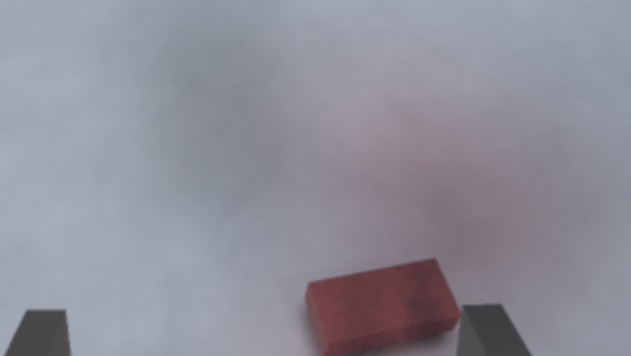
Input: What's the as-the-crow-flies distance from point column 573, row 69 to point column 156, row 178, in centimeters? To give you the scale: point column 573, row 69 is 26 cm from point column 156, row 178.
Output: 26cm
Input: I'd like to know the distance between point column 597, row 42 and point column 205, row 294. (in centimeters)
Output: approximately 30.1cm
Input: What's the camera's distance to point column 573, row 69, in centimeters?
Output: approximately 45.5cm
